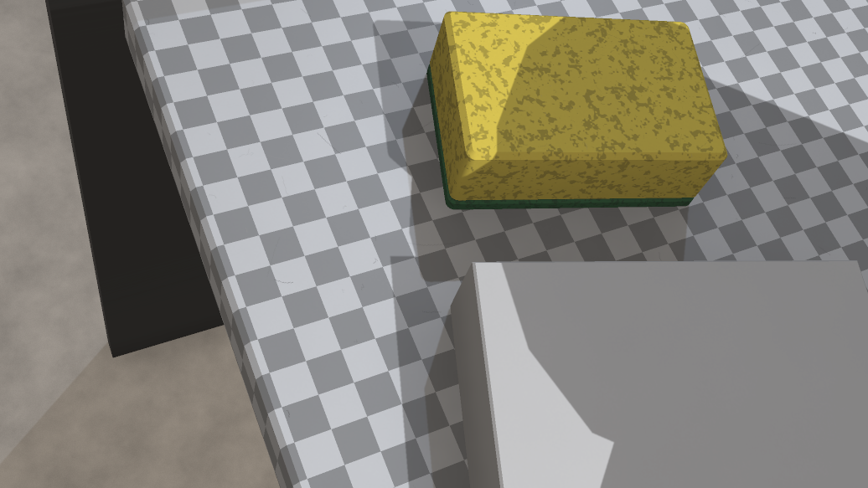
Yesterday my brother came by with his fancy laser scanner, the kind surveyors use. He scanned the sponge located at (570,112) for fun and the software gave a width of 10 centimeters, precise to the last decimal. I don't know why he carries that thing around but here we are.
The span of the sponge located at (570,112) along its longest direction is 14.5 centimeters.
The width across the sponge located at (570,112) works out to 10 centimeters.
